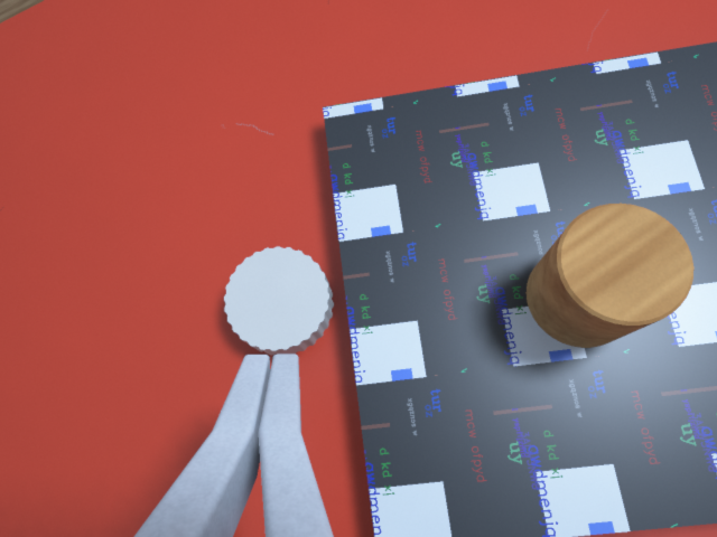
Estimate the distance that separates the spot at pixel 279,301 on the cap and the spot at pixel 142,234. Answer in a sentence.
As the crow flies, the spot at pixel 279,301 on the cap to the spot at pixel 142,234 is 6.9 cm.
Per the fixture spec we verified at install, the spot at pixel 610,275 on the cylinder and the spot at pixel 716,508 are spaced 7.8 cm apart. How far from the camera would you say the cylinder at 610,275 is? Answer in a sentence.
In camera coordinates, the cylinder at 610,275 has a depth of 14.6 cm.
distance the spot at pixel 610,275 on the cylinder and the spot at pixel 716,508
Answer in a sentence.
As the crow flies, the spot at pixel 610,275 on the cylinder to the spot at pixel 716,508 is 7.8 cm.
